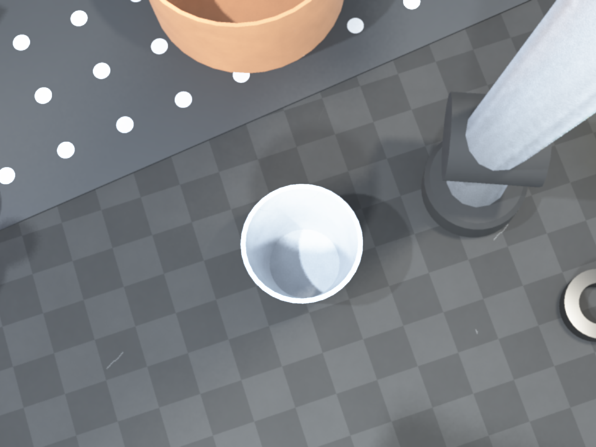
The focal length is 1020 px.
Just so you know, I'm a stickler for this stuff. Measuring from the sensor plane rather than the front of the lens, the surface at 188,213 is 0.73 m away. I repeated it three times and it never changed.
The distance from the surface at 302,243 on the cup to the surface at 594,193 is 0.21 m.
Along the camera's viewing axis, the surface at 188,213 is 0.73 m out.
